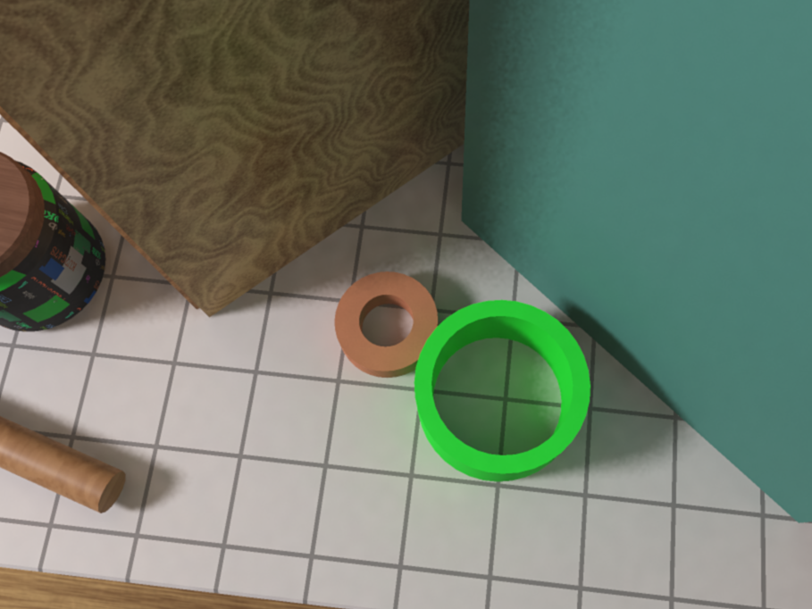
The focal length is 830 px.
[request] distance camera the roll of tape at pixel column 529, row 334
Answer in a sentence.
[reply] The range from the camera to the roll of tape at pixel column 529, row 334 is 47.8 cm.
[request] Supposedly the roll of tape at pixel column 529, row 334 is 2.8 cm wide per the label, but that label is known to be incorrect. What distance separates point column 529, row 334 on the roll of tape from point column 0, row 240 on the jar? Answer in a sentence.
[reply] Taking depth into account, point column 529, row 334 on the roll of tape and point column 0, row 240 on the jar are 28.6 cm apart.
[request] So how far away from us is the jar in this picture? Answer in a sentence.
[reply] The distance from the camera to the jar is 42.6 cm.
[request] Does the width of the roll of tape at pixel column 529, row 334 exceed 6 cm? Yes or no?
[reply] Yes
